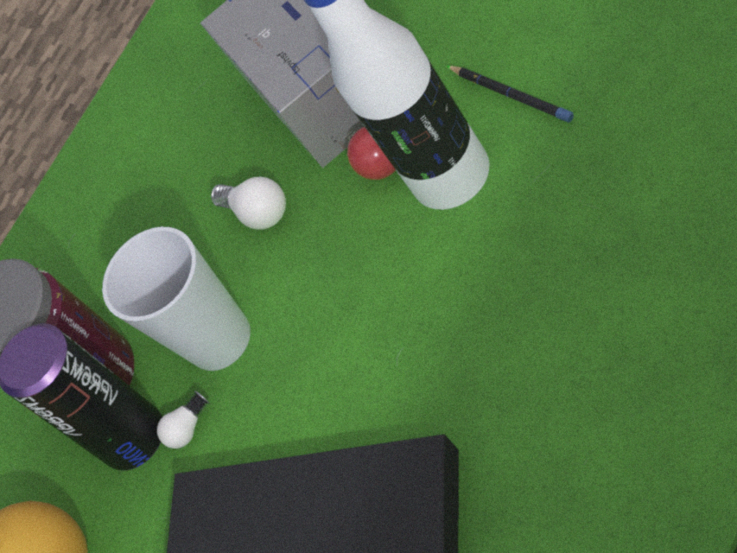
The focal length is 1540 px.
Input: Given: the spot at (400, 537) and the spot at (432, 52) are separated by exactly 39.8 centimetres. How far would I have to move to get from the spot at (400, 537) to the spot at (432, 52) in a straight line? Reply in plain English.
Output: Using the given value, 39.8 centimetres.
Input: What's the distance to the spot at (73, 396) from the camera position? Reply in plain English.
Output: The depth is 100.6 centimetres.
